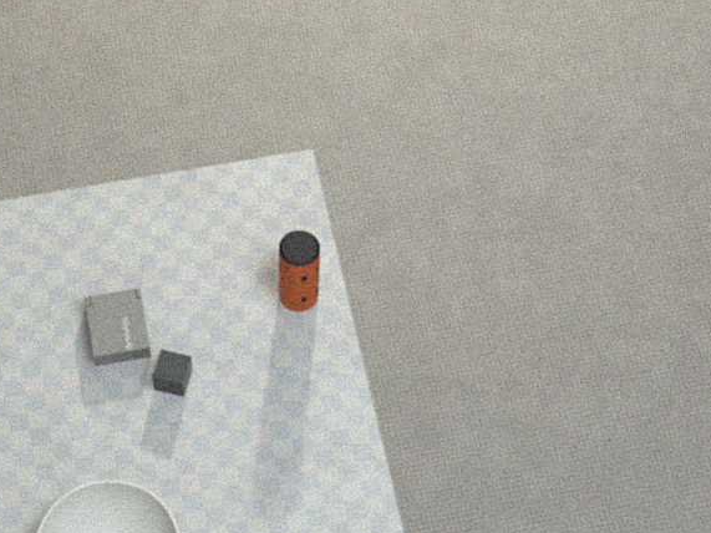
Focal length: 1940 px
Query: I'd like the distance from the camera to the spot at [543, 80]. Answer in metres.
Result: about 3.58 m
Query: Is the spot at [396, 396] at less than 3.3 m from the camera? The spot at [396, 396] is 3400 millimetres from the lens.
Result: no
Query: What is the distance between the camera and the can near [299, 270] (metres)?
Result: about 2.56 m
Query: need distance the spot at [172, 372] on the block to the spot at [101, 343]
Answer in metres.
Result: about 0.11 m
